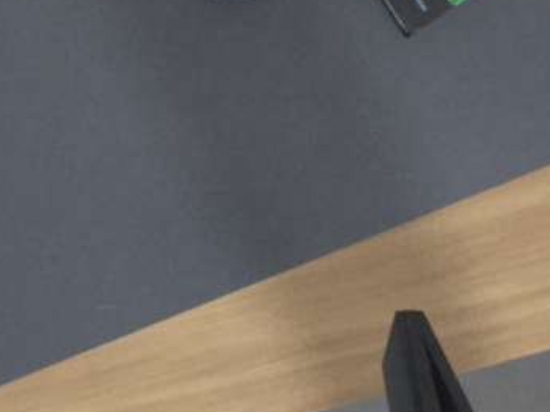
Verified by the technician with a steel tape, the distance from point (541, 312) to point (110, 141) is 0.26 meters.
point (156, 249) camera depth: 0.45 meters
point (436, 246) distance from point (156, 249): 0.16 meters
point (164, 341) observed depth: 0.45 meters
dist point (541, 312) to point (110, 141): 0.26 meters
